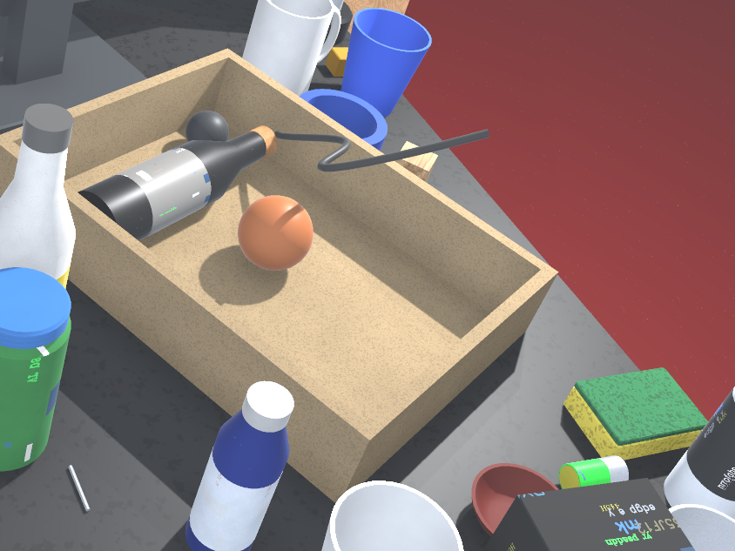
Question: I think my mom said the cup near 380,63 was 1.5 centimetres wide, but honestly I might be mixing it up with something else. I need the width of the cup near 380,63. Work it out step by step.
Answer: Distance from the camera ≈ 121.5 cm
Edge pixels: (350, 40), (412, 76)
Span in pixels = sqrt((412 - 350)^2 + (76 - 40)^2) = 72 px
Focal length ≈ 1120 px
Physical span = distance from the camera * span in pixels / focal length = 121.5 * 72 / 1120 = 7.8 cm
